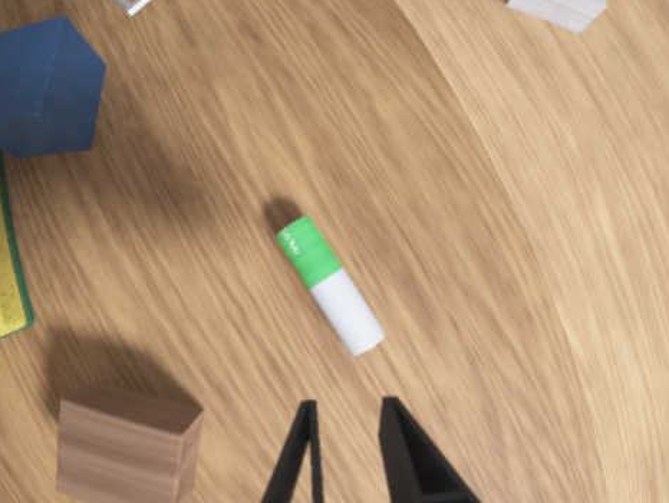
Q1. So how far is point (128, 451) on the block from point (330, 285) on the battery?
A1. 87 mm

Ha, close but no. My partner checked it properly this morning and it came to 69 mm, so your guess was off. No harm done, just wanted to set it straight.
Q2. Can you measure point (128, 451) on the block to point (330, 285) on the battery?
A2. 69 mm

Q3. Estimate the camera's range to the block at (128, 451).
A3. 89 mm

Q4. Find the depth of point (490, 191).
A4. 130 mm

